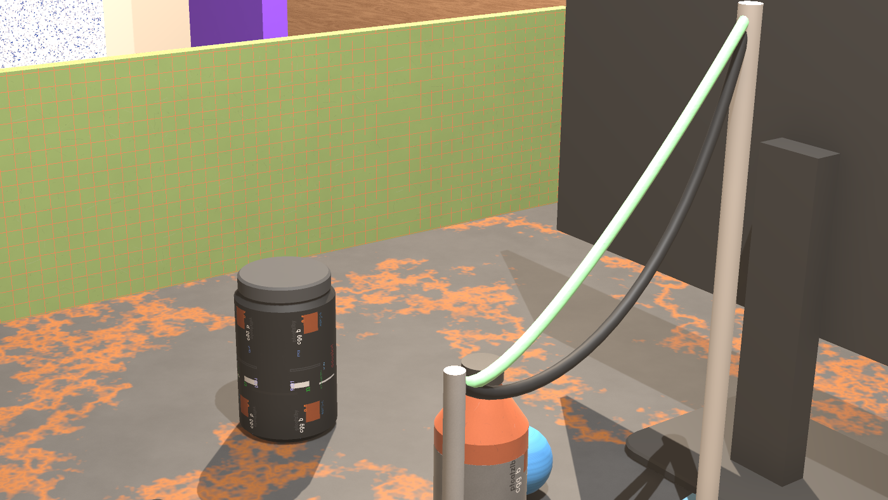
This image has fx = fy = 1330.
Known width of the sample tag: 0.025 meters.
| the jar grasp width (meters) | 0.08 |
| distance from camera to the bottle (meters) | 0.91 |
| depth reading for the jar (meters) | 1.1 |
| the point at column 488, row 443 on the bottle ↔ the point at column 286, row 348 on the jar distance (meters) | 0.26 |
